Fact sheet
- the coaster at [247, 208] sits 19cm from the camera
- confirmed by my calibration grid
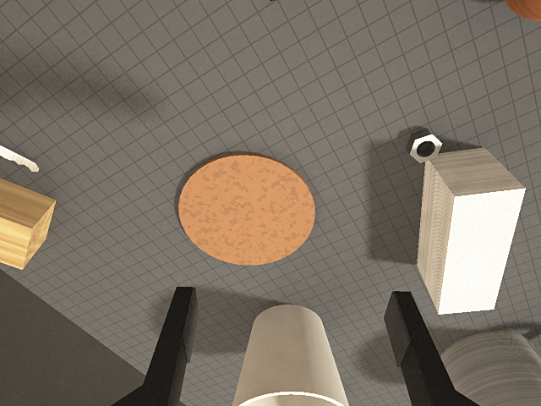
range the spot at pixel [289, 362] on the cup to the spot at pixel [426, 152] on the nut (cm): 12.3
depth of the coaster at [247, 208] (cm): 19
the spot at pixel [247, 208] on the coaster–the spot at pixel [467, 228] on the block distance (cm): 9.9
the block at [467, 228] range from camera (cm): 15.6
